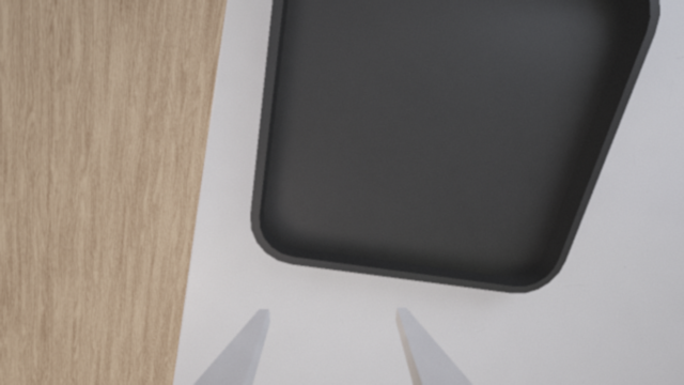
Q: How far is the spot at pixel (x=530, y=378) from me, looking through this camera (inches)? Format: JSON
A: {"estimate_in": 10.7}
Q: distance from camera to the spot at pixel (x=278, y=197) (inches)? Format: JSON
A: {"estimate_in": 8.3}
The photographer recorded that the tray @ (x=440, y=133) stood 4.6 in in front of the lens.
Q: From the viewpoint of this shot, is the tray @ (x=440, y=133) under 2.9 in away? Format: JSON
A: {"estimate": false}
